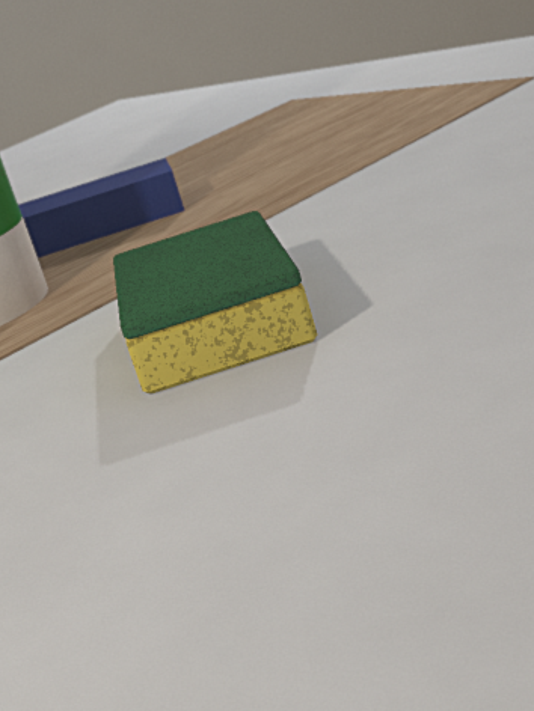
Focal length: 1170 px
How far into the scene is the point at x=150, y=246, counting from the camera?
0.517 m
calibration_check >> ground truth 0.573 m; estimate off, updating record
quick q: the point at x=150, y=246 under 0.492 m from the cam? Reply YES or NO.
NO
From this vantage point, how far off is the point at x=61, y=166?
1.052 m
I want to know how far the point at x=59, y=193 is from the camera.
0.779 m
